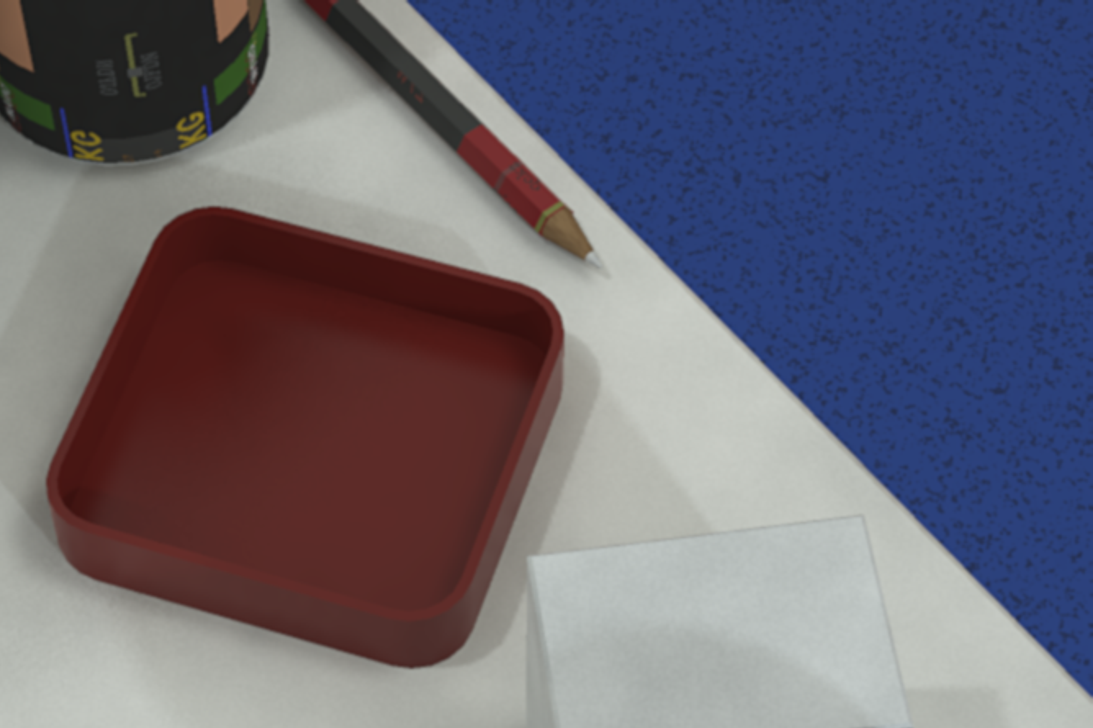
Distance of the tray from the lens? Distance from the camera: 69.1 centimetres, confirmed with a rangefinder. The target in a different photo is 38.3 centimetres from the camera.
Using the given value, 69.1 centimetres.
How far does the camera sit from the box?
The depth is 57.8 centimetres.
